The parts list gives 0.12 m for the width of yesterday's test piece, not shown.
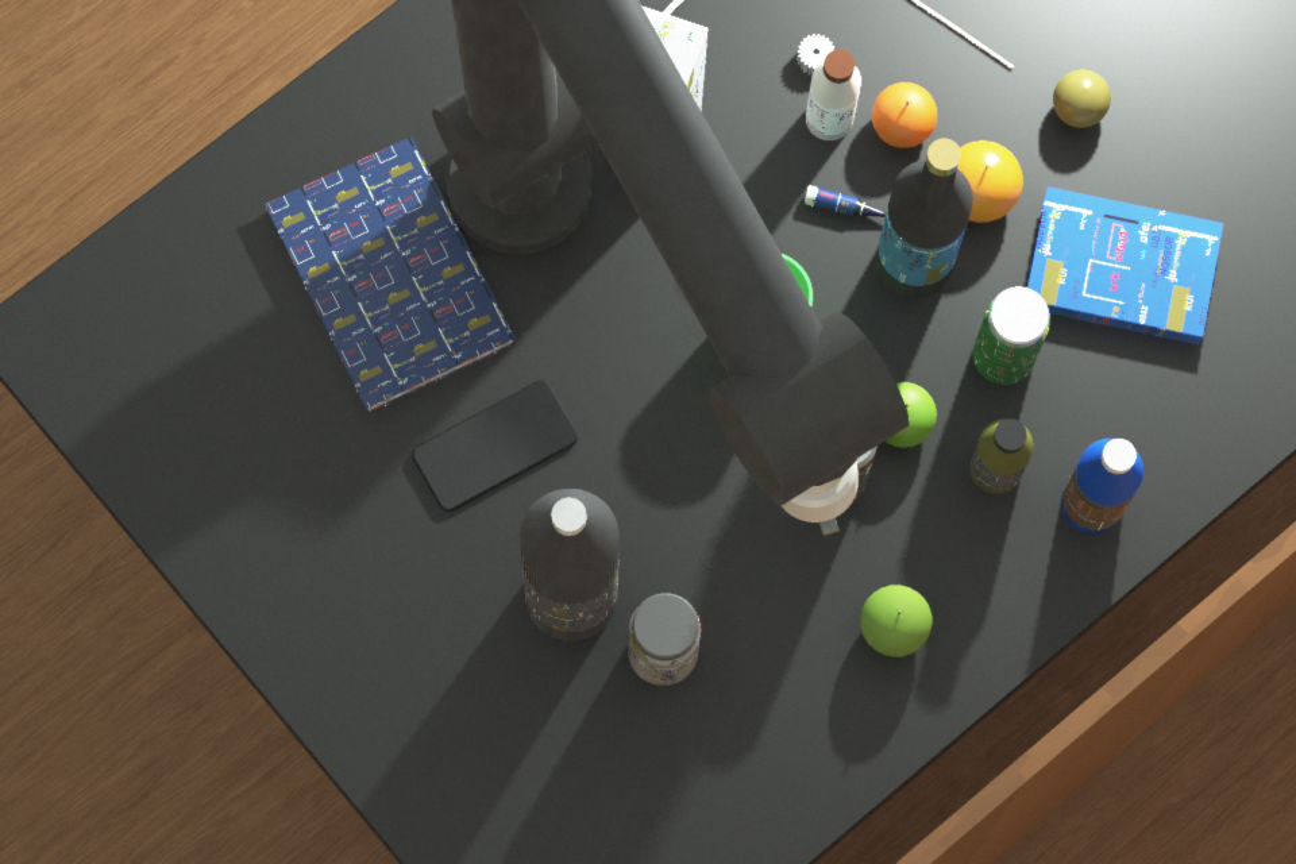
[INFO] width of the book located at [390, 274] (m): 0.16
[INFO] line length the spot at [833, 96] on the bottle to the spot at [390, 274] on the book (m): 0.46
